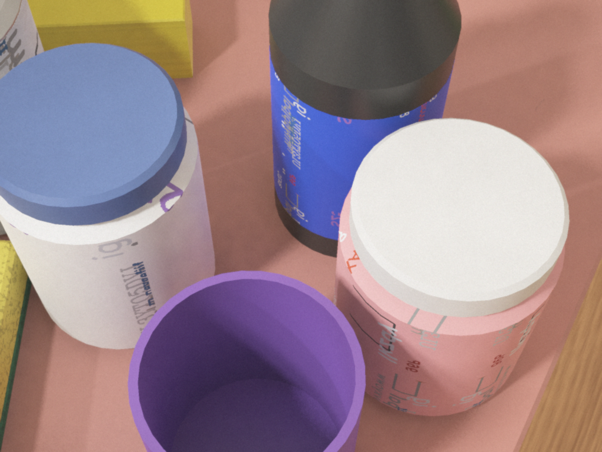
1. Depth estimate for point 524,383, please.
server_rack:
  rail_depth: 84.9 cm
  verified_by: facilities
Roughly 37.1 cm.
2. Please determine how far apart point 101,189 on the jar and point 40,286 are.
Roughly 7.3 cm.
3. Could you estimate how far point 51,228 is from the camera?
Roughly 30.1 cm.
